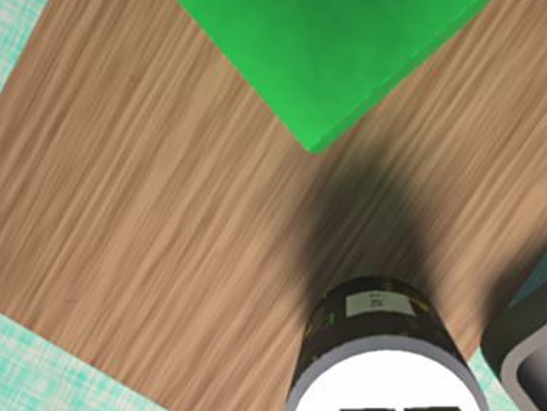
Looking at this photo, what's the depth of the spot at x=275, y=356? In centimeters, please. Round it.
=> 30 cm
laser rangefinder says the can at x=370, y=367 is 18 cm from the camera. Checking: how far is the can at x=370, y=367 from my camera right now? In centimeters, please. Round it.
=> 18 cm
